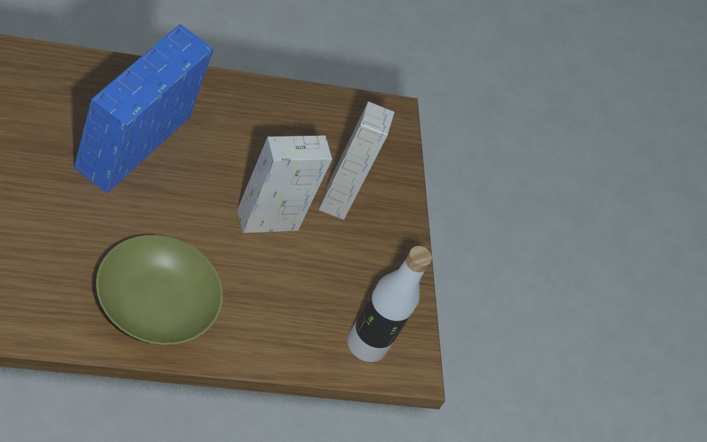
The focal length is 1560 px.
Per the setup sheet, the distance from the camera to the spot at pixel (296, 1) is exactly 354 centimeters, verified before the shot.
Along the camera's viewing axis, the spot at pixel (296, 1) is 354 centimeters out.
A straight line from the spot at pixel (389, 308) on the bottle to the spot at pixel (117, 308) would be 37 centimeters long.
